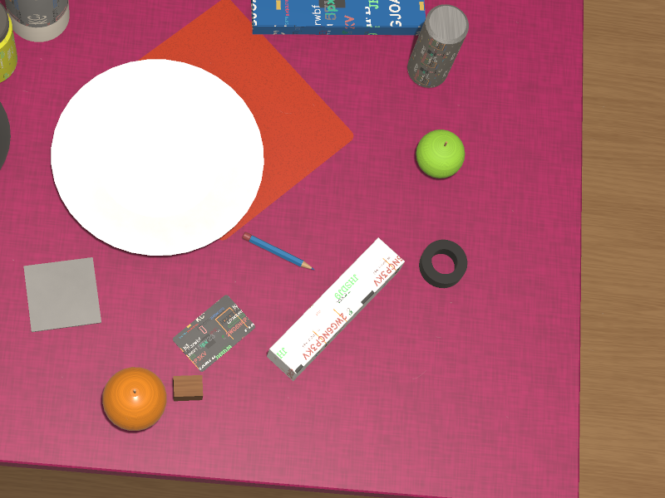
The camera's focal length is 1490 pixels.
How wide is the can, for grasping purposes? ~5 centimetres.
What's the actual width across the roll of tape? ~6 centimetres.
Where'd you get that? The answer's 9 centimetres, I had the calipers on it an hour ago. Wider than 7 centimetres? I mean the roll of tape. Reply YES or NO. YES.
